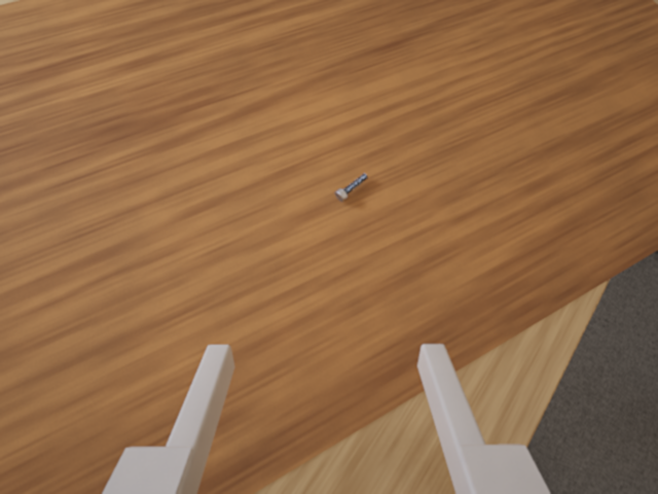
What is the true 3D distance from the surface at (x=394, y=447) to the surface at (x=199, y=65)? About 30.4 cm
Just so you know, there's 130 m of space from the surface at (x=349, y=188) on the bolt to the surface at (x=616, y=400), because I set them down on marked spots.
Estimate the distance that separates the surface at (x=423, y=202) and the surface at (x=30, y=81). About 30.6 cm
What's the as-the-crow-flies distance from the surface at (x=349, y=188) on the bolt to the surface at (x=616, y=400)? I think there's been a mix-up: it looks like 133.1 cm, not 130 m.
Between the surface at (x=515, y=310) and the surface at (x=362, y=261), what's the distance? About 10.6 cm
